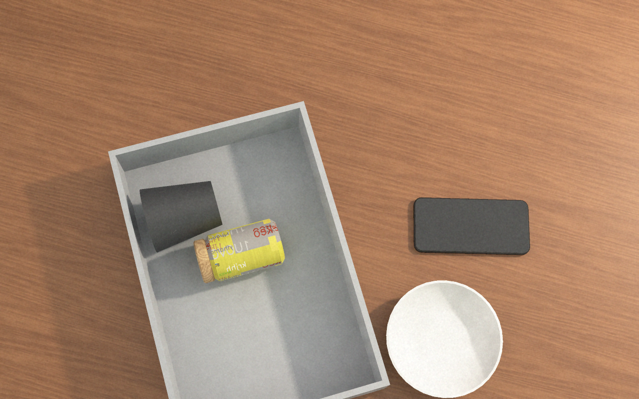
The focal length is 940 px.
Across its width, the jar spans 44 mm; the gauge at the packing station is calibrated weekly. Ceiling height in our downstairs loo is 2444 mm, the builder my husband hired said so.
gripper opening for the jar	44 mm
